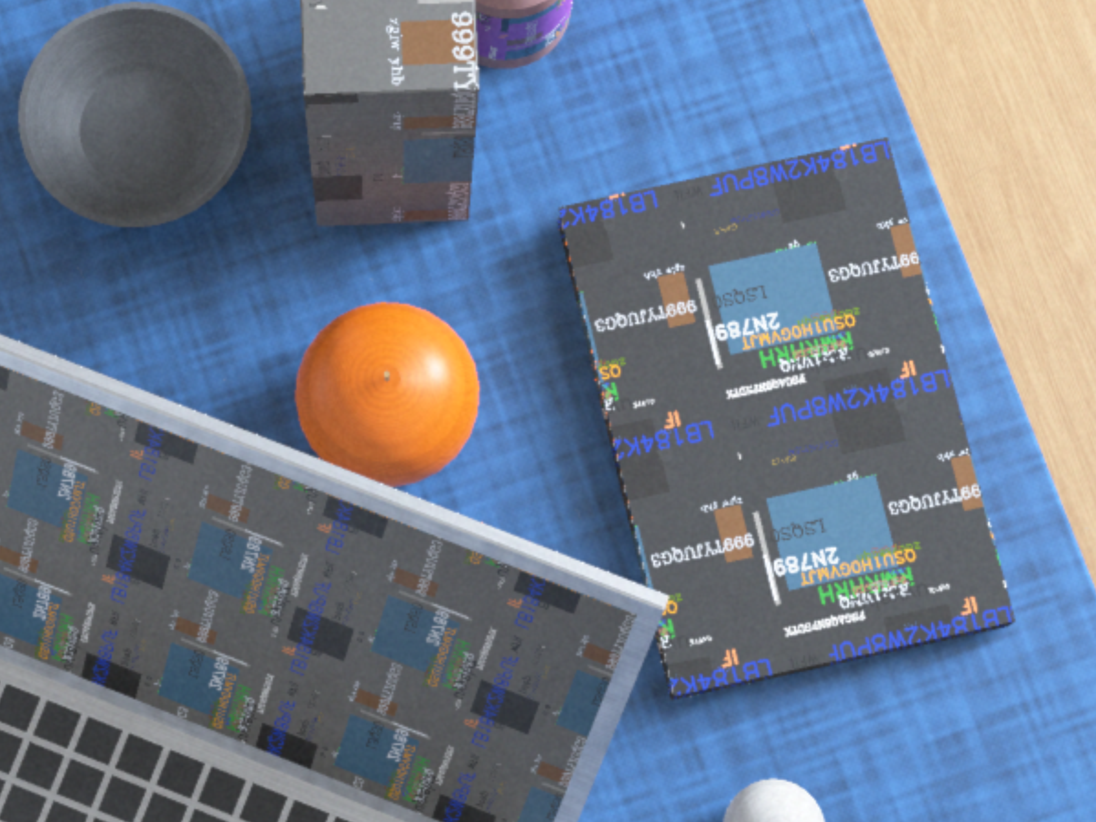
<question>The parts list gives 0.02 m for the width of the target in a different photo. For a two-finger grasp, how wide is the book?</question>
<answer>About 0.15 m.</answer>
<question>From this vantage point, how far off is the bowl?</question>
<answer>About 1.55 m.</answer>
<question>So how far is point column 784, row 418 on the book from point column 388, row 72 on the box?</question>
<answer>About 0.28 m.</answer>
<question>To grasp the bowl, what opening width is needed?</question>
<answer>About 0.1 m.</answer>
